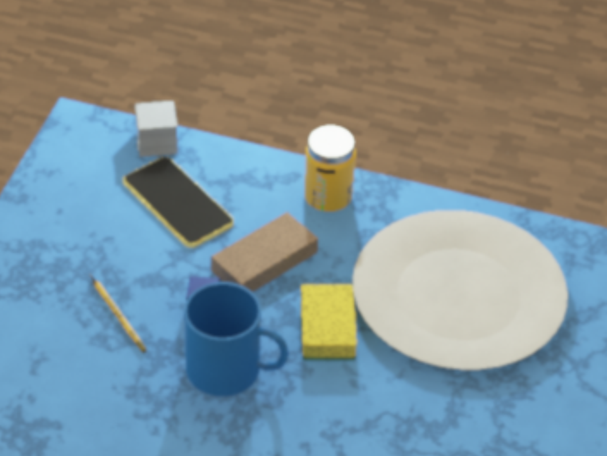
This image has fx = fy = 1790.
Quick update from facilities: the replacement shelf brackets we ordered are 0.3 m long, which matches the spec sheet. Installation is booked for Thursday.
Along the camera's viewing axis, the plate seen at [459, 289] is 2.2 m out.
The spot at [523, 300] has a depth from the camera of 2.2 m.
